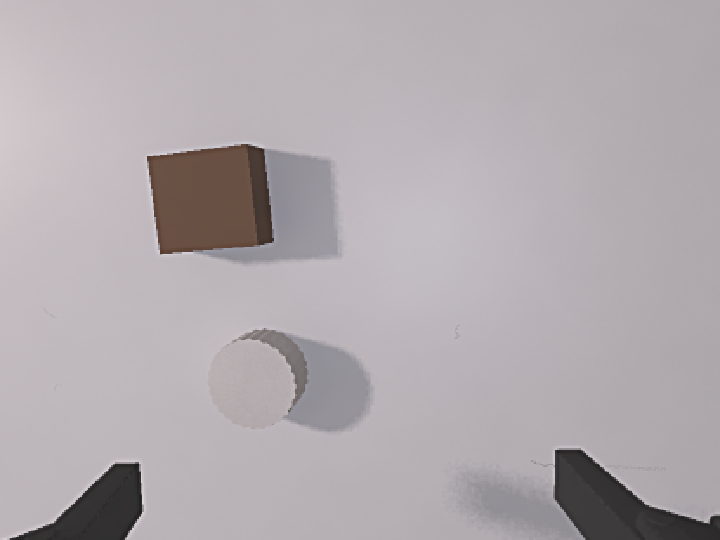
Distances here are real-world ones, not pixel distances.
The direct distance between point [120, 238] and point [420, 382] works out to 12 cm.
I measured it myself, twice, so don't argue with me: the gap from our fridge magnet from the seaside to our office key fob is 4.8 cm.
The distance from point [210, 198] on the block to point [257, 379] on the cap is 6 cm.
